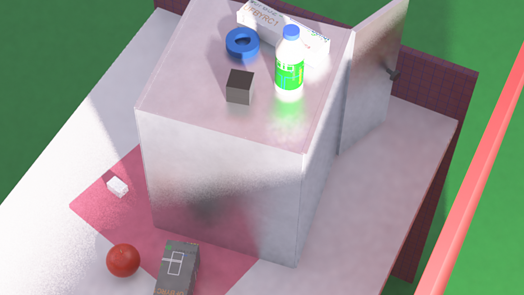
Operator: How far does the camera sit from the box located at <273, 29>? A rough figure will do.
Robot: 171 cm
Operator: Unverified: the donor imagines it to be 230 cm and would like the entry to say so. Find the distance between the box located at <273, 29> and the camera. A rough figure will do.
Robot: 171 cm
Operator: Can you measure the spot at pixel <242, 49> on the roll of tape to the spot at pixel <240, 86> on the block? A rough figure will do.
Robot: 12 cm
